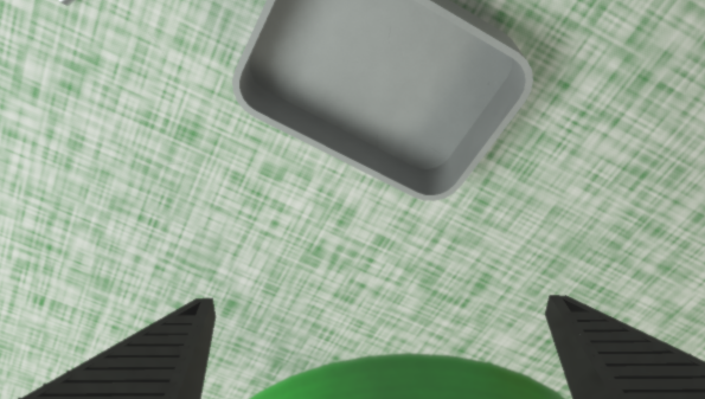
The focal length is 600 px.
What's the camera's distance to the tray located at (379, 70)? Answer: 343 mm
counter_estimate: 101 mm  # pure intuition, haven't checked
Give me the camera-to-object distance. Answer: 343 mm
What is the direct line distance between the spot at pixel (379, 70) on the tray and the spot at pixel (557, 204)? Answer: 146 mm
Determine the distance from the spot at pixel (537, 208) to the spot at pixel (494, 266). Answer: 52 mm
